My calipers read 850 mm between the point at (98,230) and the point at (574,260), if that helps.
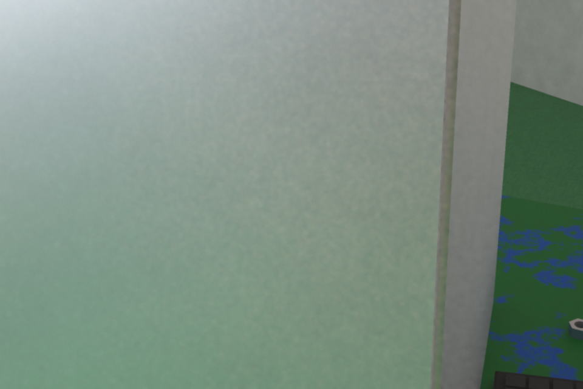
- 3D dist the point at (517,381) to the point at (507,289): 213 mm.
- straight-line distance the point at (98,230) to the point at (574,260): 850 mm.
